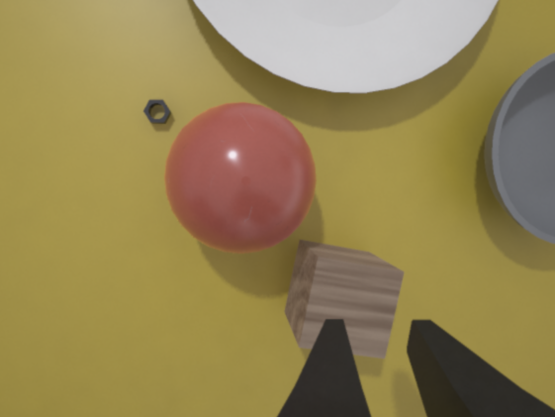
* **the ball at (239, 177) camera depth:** 112 millimeters.
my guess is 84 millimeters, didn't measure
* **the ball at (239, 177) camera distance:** 112 millimeters.
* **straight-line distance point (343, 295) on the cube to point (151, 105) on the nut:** 112 millimeters.
